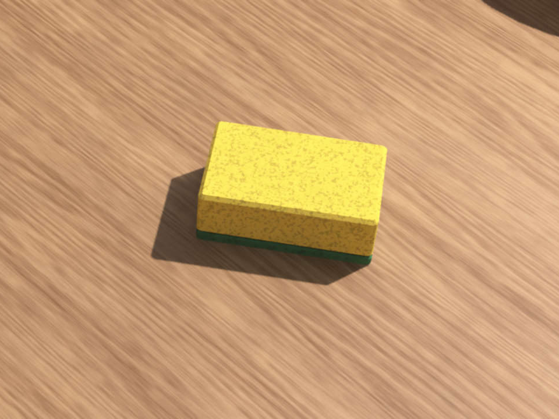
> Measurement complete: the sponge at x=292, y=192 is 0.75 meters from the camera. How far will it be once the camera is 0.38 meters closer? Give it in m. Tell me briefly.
That comes to 0.37 meters.
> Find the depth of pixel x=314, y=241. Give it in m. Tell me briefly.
The camera is 0.76 meters from pixel x=314, y=241.
